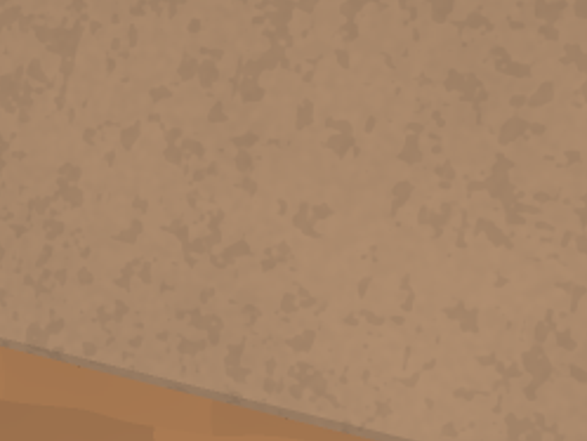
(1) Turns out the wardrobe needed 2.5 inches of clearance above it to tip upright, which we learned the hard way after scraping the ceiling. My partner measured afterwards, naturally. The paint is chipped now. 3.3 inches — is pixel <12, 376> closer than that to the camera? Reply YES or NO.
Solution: NO.
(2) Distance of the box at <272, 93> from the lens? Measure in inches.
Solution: 1.9 inches.
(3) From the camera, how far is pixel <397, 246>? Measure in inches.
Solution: 1.8 inches.
